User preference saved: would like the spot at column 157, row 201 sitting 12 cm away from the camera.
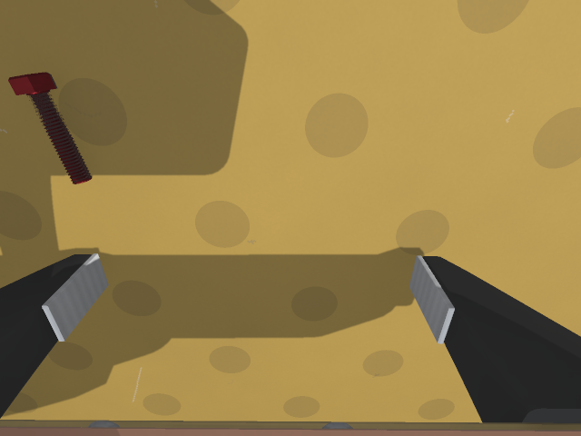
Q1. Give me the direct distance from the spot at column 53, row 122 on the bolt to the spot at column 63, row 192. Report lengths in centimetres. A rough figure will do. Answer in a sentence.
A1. As the crow flies, the spot at column 53, row 122 on the bolt to the spot at column 63, row 192 is 2 cm.

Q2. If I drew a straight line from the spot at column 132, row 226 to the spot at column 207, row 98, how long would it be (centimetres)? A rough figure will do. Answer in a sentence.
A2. Measured point to point, the spot at column 132, row 226 and the spot at column 207, row 98 are 5 cm apart.

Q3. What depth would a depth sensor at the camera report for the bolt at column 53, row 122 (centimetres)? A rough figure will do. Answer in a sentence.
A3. The depth of the bolt at column 53, row 122 is 7 cm.

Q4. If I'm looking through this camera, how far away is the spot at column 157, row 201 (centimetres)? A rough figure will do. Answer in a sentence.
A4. The depth of the spot at column 157, row 201 is 9 cm.

